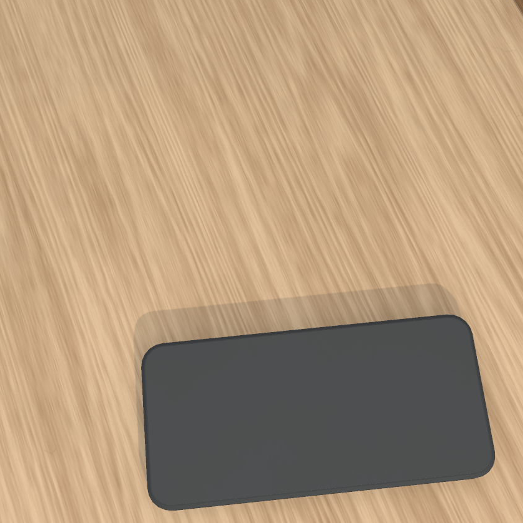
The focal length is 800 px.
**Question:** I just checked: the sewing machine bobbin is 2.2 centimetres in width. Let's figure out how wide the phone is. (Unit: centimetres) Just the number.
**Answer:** 6.9

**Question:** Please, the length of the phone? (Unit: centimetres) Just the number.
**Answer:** 14.2

